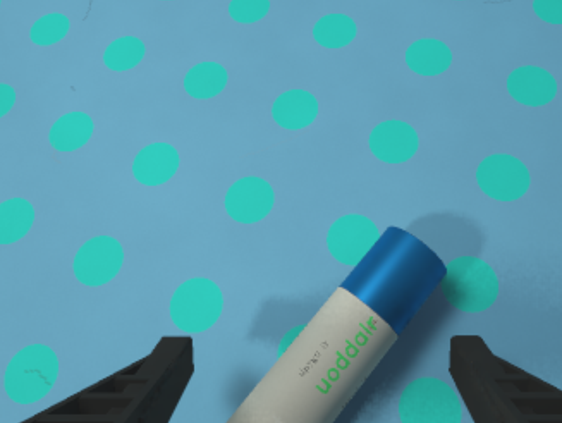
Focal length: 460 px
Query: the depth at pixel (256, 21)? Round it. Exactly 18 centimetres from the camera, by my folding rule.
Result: 18 centimetres
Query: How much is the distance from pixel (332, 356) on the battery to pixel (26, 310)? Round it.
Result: about 10 centimetres
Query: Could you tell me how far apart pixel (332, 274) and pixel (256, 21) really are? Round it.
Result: about 11 centimetres
